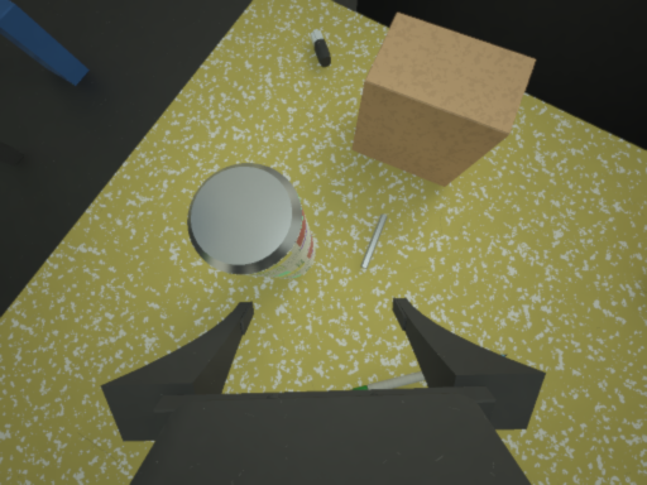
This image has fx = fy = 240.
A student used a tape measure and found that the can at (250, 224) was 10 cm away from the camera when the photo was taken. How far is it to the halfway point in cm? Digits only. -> 5
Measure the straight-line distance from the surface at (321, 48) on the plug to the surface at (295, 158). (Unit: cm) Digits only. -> 12.2
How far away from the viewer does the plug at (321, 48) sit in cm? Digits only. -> 25
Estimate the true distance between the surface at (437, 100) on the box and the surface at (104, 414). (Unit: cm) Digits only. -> 36.8
